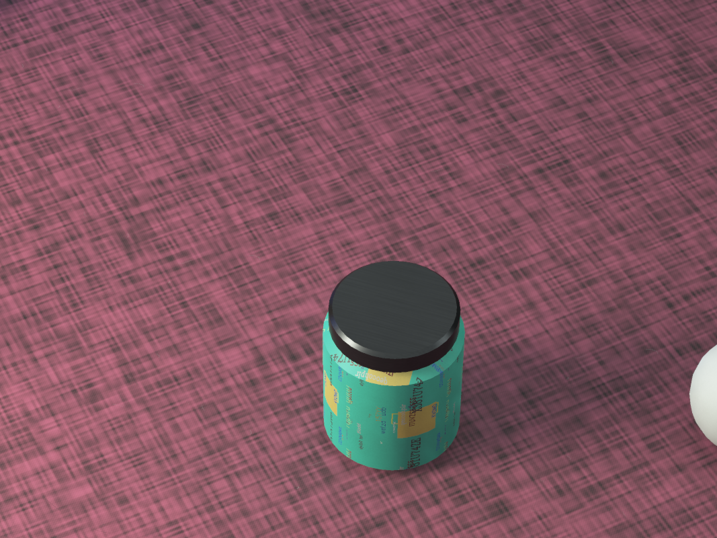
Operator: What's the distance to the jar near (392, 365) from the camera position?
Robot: 117.5 cm
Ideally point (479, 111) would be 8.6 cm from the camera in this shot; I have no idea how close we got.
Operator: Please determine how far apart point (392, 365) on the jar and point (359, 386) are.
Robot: 2.6 cm
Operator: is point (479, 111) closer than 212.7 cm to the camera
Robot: yes
